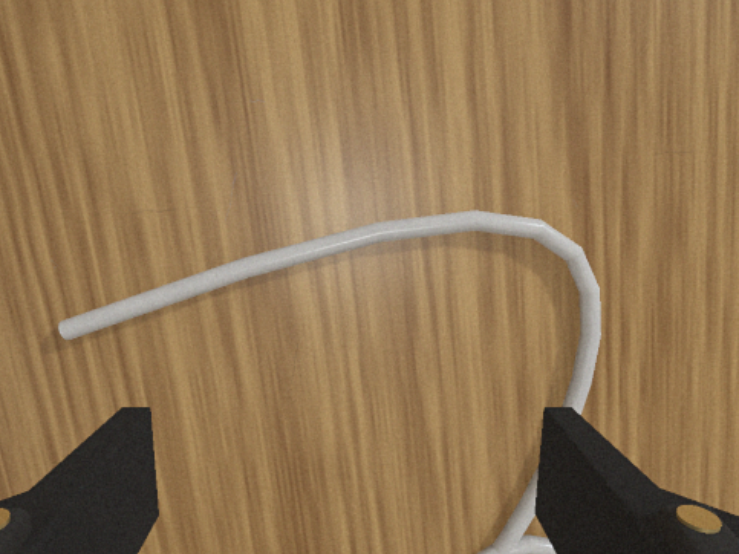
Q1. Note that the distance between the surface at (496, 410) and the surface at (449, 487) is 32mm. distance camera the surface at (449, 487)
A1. about 181mm

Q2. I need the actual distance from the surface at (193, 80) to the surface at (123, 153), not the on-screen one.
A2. about 30mm

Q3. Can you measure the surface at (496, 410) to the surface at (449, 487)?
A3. 32mm

